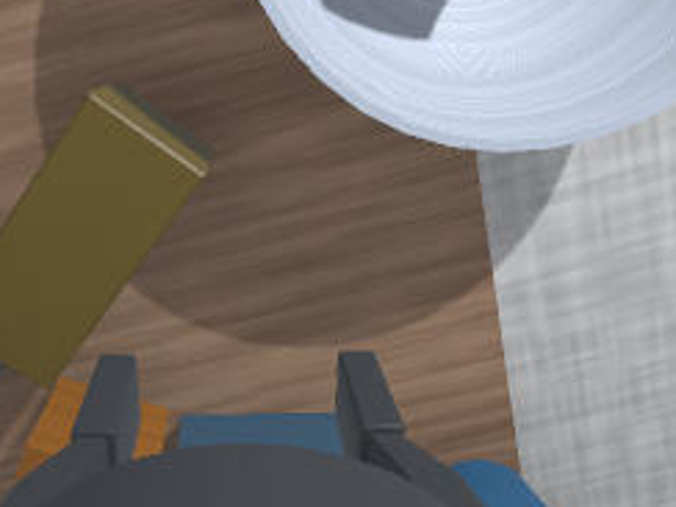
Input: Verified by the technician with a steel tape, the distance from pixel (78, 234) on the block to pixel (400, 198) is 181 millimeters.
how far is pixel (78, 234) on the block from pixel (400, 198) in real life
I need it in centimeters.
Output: 18.1
